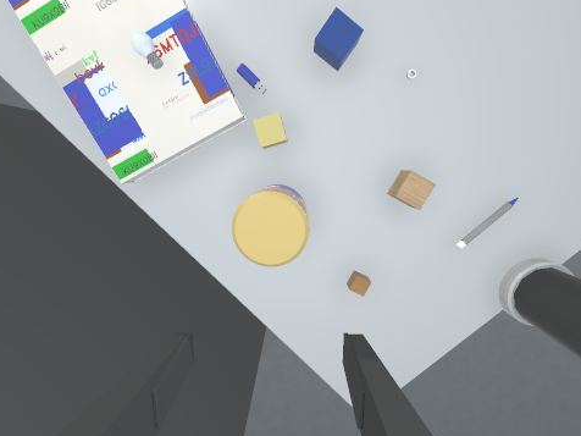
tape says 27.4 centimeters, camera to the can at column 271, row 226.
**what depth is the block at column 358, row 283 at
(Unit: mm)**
374 mm from the camera.

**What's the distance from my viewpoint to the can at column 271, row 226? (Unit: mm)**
The stated value is 274 mm.

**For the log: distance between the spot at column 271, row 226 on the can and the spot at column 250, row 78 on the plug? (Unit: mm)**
It comes to 185 mm.

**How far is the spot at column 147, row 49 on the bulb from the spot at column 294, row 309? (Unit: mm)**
It comes to 353 mm.

